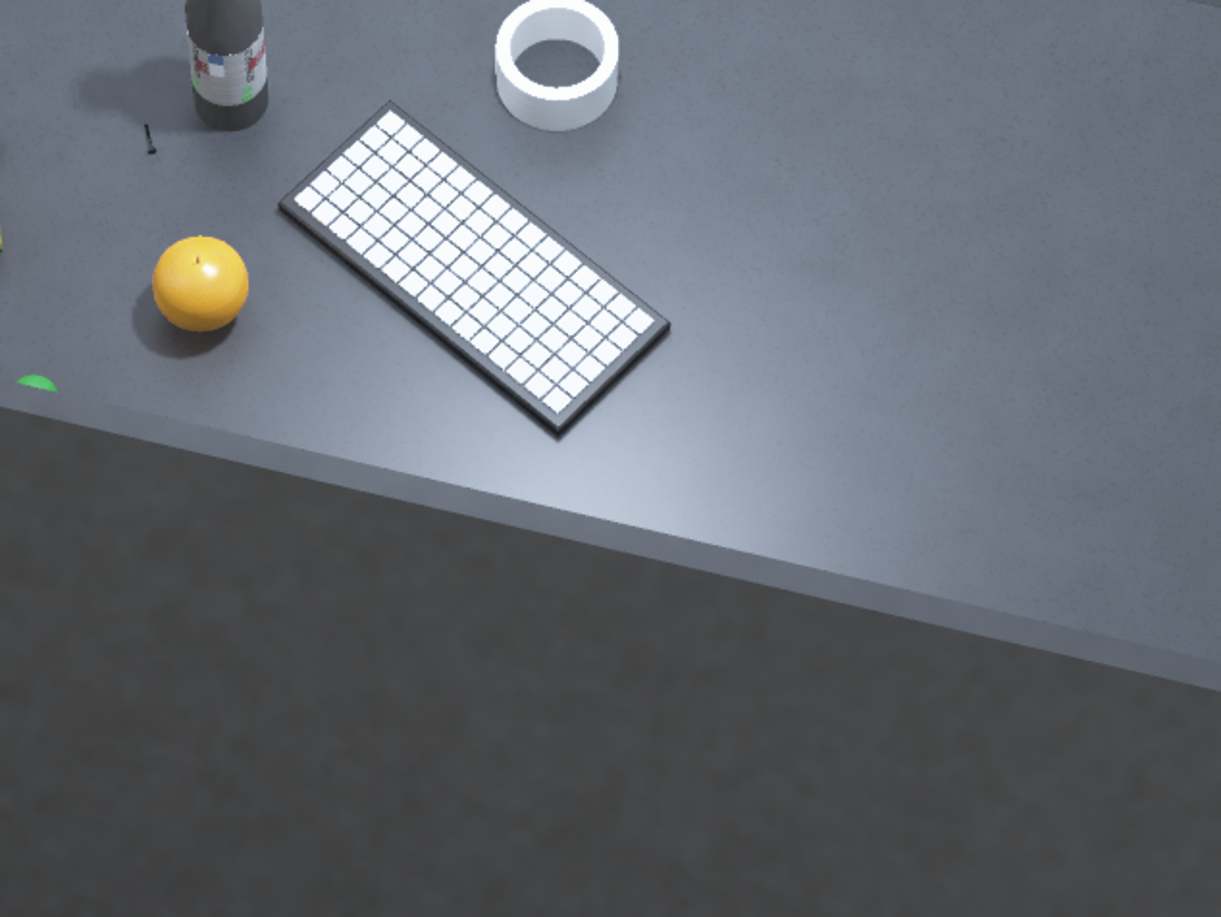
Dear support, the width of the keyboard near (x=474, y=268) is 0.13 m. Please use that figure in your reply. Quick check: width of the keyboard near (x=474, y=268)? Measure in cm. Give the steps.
True span = 13.0 cm (from the question)
So the width is 13.0 cm.
